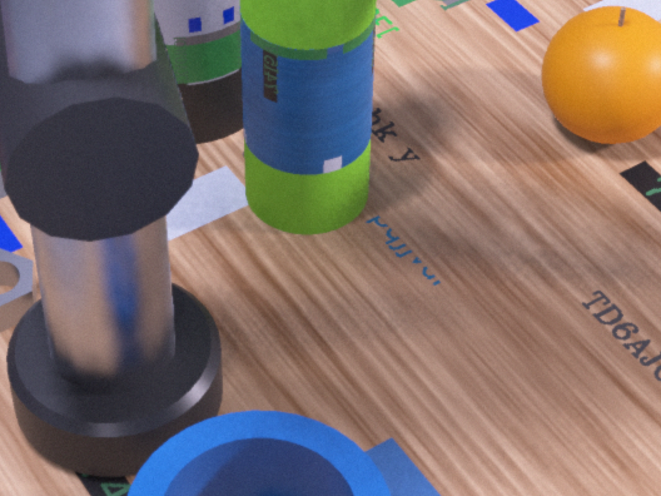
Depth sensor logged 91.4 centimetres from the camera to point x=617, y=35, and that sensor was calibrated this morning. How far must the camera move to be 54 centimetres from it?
37.4 centimetres
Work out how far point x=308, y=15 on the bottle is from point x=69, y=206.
17.8 centimetres
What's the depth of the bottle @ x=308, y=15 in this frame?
80.2 centimetres
